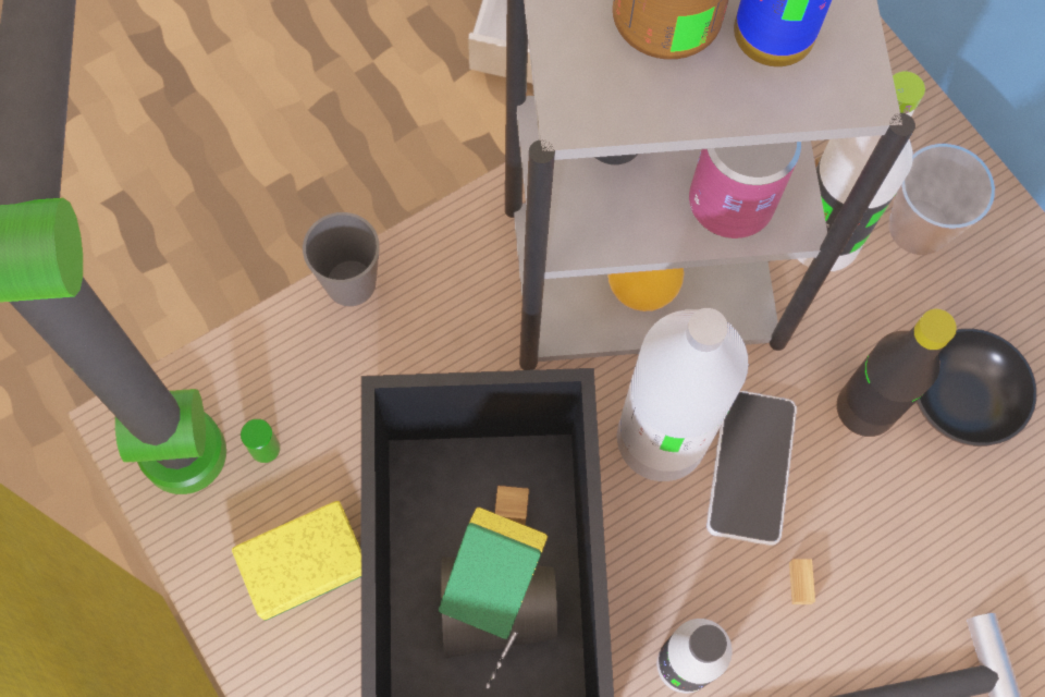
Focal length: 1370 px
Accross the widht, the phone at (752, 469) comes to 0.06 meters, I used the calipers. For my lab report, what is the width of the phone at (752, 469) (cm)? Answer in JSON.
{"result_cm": 6}
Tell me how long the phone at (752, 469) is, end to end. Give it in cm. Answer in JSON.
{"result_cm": 12.2}
